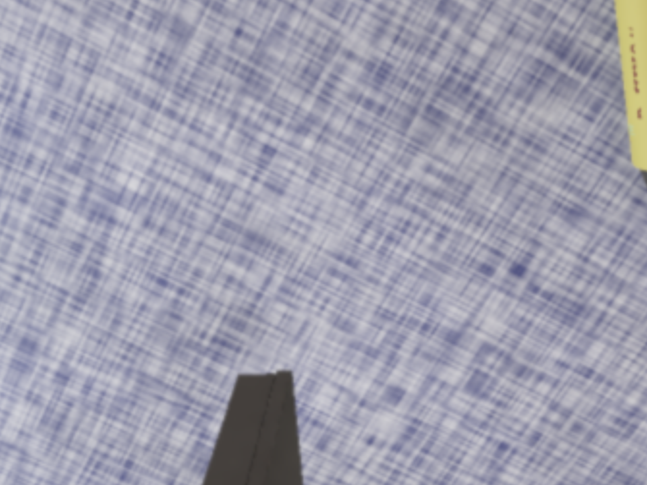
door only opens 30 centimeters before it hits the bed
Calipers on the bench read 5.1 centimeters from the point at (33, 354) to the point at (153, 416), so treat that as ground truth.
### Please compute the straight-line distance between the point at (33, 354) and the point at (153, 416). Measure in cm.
5.1 cm.

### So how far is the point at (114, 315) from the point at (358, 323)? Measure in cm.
Around 9.1 cm.

